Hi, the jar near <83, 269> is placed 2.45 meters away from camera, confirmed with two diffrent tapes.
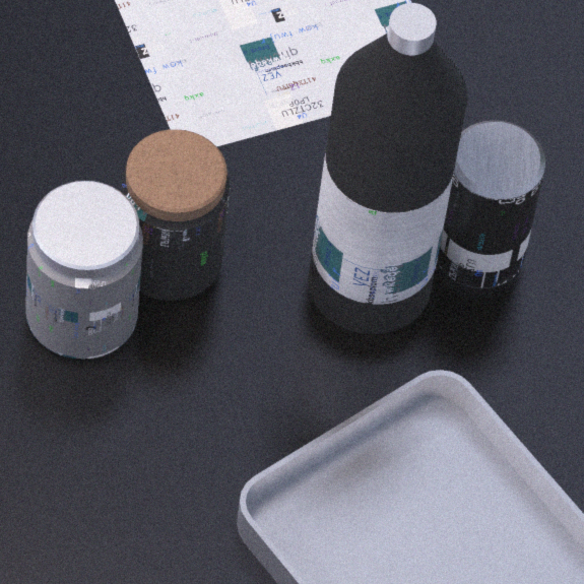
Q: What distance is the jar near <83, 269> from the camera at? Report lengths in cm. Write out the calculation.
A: Depth ≈ 245.0 cm (as stated)
Answer: 245.0 cm
